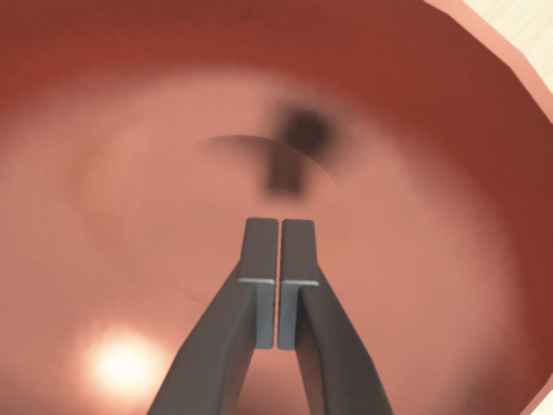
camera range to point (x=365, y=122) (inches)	5.1
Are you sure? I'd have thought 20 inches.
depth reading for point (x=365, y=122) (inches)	5.1
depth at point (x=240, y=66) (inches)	4.8
